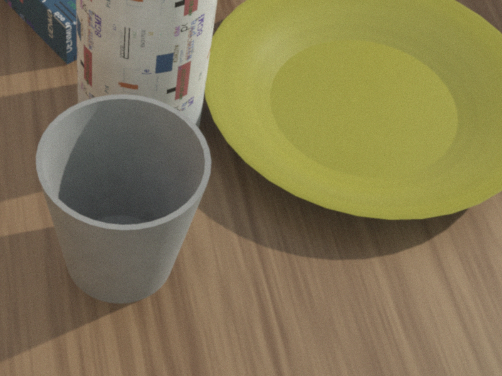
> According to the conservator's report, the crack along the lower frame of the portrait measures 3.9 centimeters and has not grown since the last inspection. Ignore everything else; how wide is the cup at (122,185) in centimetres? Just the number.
8
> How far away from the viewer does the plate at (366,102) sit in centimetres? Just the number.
60.7
